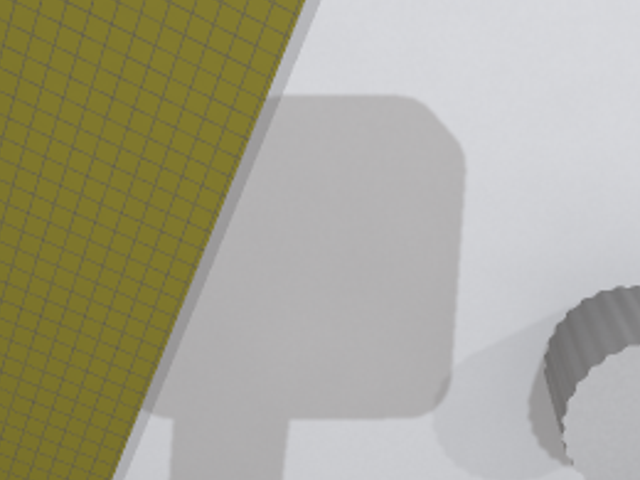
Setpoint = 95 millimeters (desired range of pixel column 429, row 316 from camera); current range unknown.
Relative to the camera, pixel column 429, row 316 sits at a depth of 131 millimeters.
